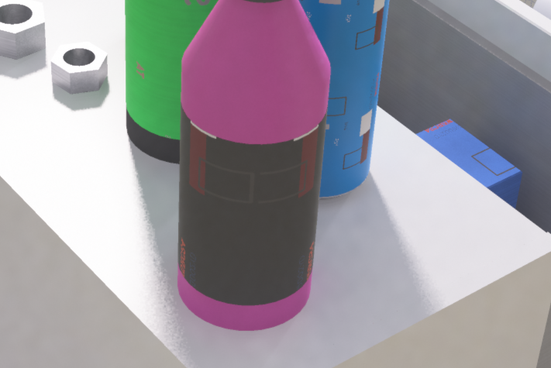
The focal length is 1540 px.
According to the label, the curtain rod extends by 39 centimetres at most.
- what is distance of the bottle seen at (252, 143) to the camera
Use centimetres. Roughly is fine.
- 60 centimetres
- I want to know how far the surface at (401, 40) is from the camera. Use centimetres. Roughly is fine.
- 98 centimetres
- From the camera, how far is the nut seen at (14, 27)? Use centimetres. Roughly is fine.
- 80 centimetres
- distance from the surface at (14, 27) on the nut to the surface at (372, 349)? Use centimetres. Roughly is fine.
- 27 centimetres
